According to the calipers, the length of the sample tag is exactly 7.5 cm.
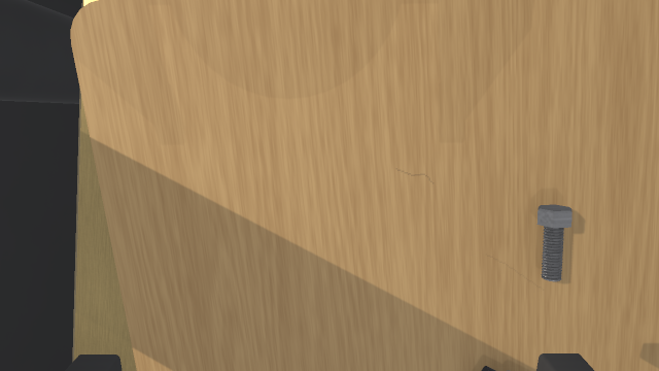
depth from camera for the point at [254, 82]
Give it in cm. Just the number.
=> 16.2
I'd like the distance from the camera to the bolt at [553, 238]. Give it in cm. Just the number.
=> 16.5
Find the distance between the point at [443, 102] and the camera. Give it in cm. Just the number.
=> 16.4
